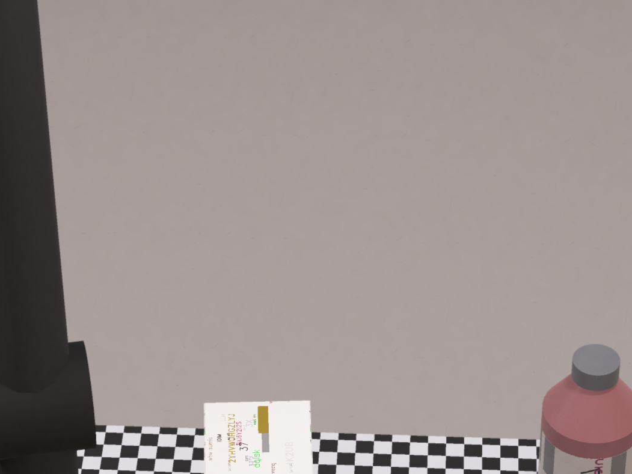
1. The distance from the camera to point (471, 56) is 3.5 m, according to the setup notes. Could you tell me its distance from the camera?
3.5 m.
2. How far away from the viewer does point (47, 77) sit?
3.47 m.
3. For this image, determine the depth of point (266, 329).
3.1 m.
